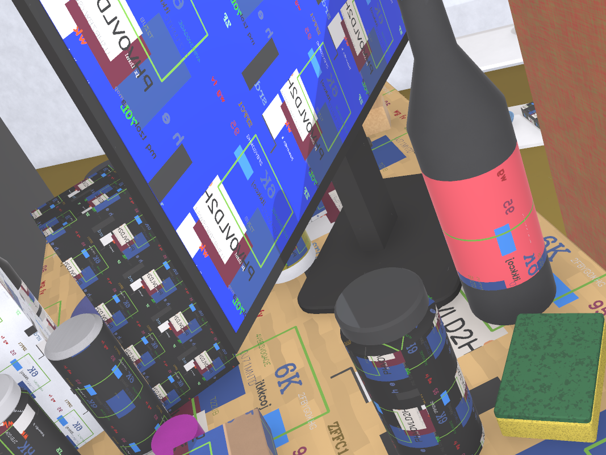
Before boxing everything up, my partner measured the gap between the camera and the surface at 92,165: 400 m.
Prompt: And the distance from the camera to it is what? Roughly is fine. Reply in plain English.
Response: That 400 m doesn't fit this picture. I'd estimate 400 centimetres.

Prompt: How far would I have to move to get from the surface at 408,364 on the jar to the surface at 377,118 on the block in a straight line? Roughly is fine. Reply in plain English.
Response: Around 57 centimetres, point to point.

